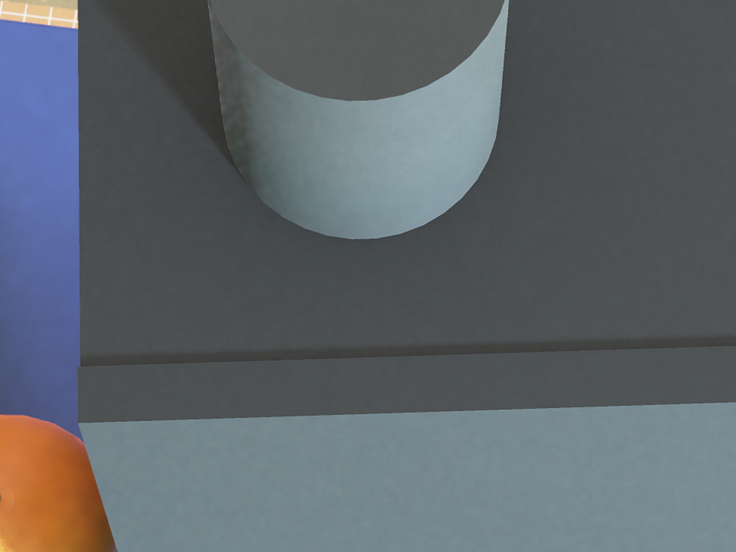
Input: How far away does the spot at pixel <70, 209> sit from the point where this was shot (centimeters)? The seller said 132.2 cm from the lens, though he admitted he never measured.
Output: The spot at pixel <70, 209> sits about 133.2 cm away.
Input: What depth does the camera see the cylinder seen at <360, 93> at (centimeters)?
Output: I'd estimate 70.5 cm.
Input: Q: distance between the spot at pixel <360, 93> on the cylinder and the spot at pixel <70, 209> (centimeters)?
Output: Close to 63.7 cm.
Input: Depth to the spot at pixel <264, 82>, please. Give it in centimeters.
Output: Depth: 71.3 cm.
